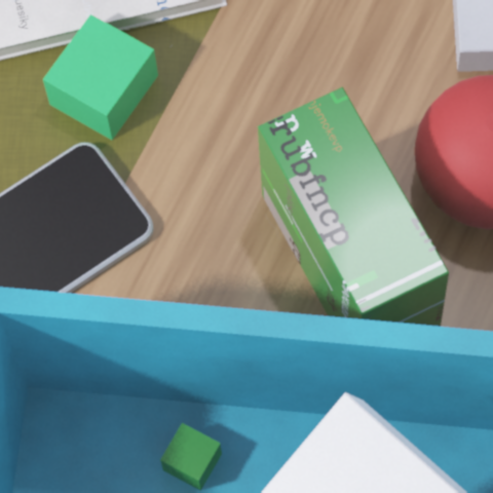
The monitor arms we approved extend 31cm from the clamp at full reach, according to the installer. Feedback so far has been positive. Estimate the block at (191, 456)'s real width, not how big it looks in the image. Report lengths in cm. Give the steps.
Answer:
Distance ≈ 108.5 cm
Endpoints: (169, 445), (213, 468)
Apparent size = √((213 - 169)² + (468 - 445)²) = 50 px
Focal length ≈ 2130 px
Real size = distance · apparent size / focal length = 108.5 · 50 / 2130 = 2.5 cm
